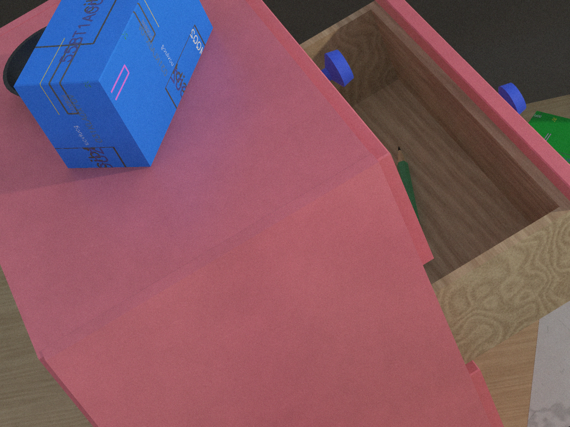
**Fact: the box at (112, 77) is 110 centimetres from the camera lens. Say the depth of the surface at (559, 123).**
178.8 centimetres

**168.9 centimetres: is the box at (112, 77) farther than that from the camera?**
nope

